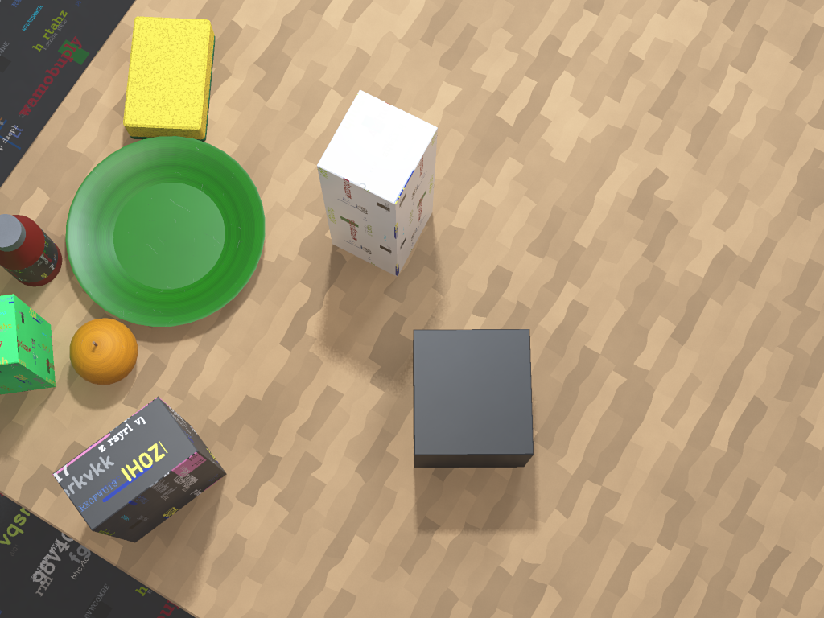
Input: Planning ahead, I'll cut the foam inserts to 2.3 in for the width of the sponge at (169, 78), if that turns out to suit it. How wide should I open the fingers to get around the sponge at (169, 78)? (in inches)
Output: 3.1
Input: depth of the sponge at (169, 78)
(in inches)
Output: 46.8
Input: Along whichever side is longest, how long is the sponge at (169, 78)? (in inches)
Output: 4.6
